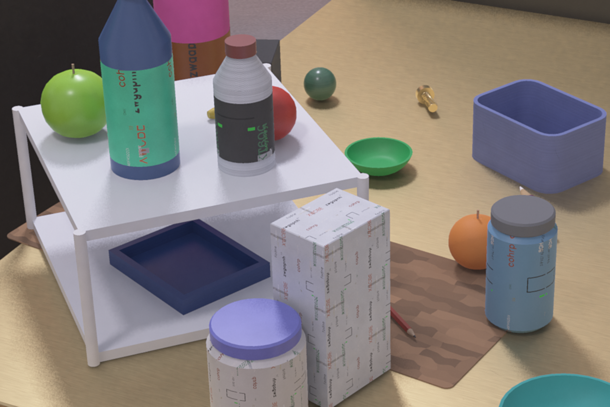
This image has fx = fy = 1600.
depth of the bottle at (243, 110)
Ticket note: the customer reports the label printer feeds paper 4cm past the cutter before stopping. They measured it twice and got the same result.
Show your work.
Real span ≈ 5.7 cm
Endpoints: (214, 106), (272, 104)
Span in pixels = √((272 - 214)² + (106 - 104)²) = 58 px
Distance = focal length × real span / span in pixels = 1600 × 5.7 / 58 = 157.2 cm
